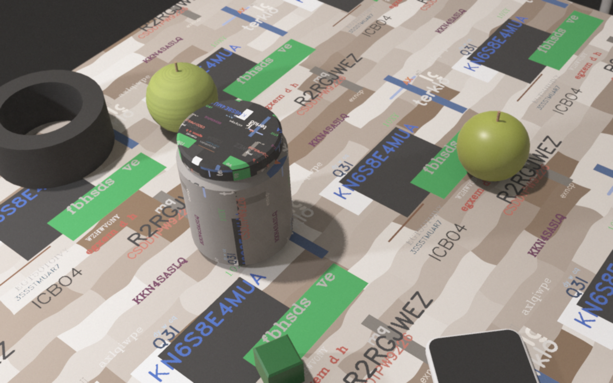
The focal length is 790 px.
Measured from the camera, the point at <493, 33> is 858 millimeters away.
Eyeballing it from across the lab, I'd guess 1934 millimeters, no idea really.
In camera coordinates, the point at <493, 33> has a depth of 858 millimeters.
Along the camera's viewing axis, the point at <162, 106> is 719 millimeters out.
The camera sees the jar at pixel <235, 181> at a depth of 574 millimeters.
